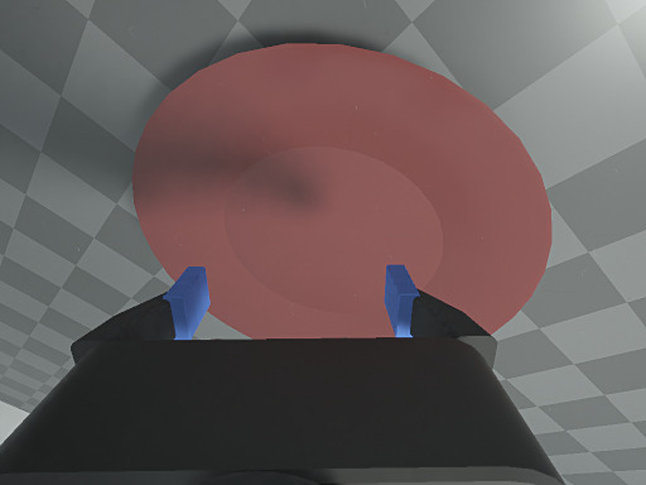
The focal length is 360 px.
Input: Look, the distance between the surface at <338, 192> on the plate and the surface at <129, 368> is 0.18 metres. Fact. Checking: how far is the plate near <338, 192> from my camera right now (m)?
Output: The depth is 0.25 metres.
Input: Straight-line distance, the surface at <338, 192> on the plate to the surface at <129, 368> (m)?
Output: Straight line: 0.18 metres.
